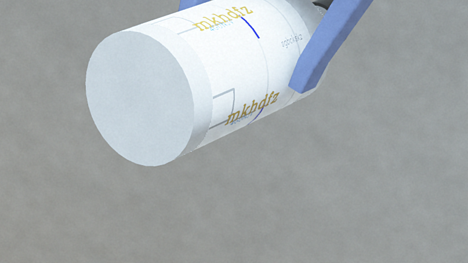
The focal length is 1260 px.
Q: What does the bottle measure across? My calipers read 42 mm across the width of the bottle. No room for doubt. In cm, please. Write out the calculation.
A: Actual size = 4.2 cm (your figure)
There's nothing to calculate: the width is 4.2 cm.
